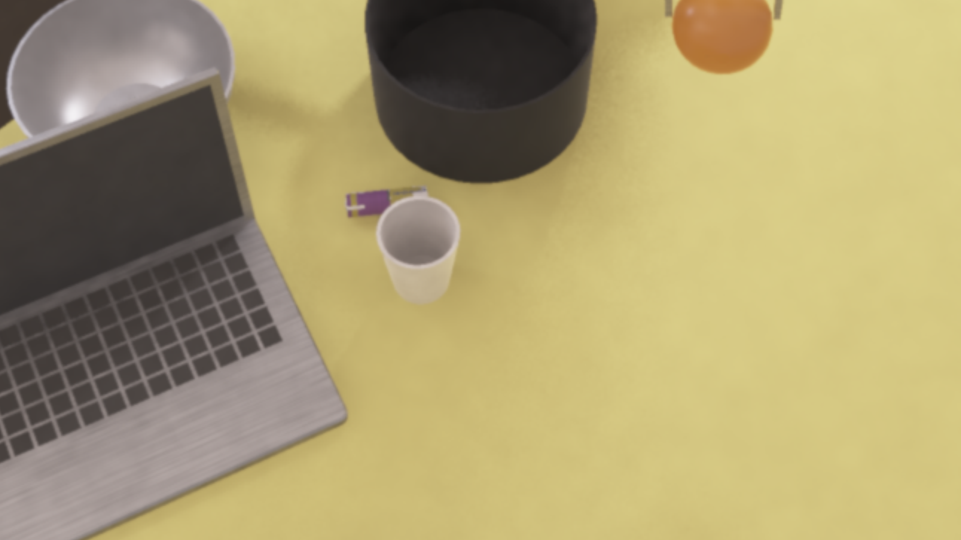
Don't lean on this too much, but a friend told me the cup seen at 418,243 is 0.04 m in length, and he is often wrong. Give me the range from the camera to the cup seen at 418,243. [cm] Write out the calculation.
True size ≈ 8.7 cm
Edges: (418, 197), (418, 302)
Size in the image = 302 − 197 = 105 px
Focal length ≈ 1720 px
Distance = focal length × true size / size in the image = 1720 × 8.7 / 105 = 142.5 cm
